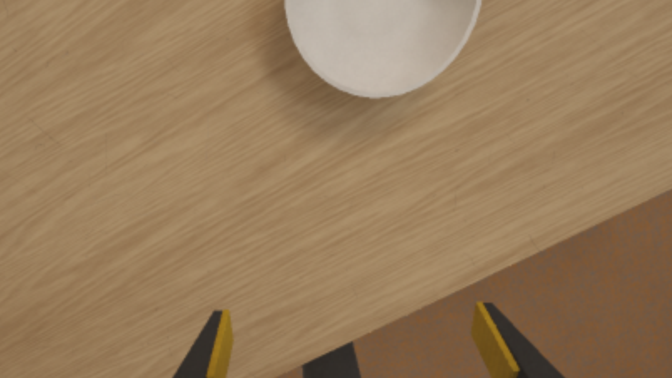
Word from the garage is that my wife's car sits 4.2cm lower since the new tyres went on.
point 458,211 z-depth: 35.1cm
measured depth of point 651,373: 178.4cm
